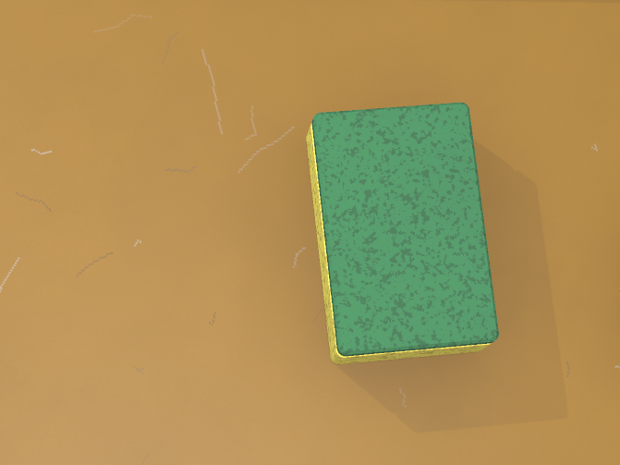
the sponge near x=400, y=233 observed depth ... 0.565 m
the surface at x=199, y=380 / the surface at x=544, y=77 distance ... 0.181 m
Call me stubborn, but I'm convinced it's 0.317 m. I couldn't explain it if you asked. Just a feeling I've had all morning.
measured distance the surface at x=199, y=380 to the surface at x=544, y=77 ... 0.181 m
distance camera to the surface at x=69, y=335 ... 0.569 m
